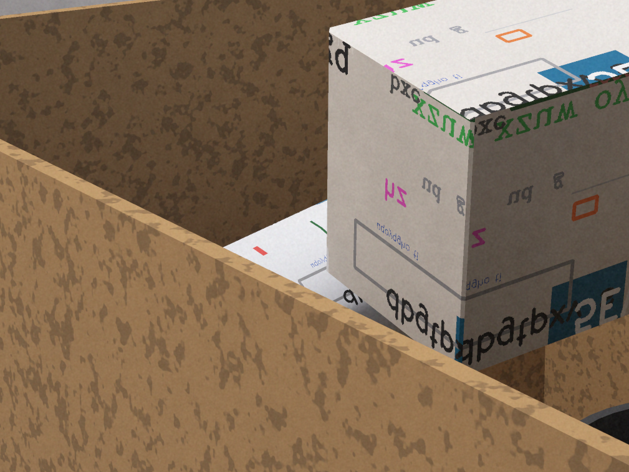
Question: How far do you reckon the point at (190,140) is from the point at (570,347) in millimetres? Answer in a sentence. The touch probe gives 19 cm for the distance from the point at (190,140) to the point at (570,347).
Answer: The 3D distance between the point at (190,140) and the point at (570,347) comes to 190 millimetres.

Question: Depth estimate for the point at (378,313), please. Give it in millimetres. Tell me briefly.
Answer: The depth of the point at (378,313) is 565 millimetres.

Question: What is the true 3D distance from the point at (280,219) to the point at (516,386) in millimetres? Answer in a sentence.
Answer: In the real scene, the point at (280,219) and the point at (516,386) are separated by 140 millimetres, point to point.

